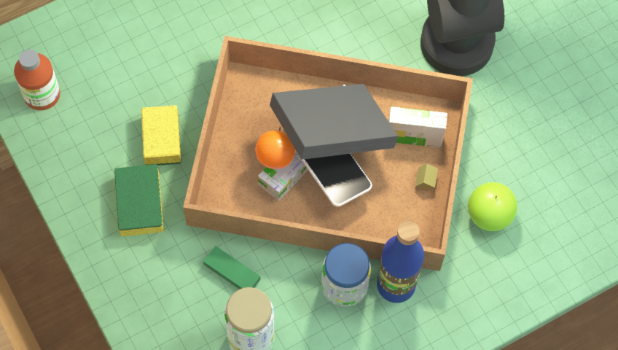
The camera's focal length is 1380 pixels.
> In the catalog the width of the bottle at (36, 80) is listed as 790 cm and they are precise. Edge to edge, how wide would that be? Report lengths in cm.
790 cm can't be right. It looks like about 6 cm.
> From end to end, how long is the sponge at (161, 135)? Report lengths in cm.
9 cm.
